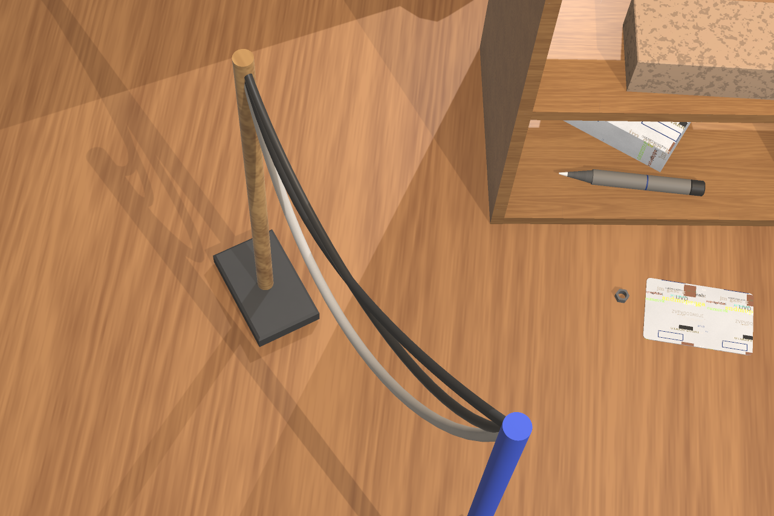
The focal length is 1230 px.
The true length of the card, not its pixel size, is 8.6 cm.
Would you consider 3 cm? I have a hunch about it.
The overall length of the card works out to 8.6 cm.
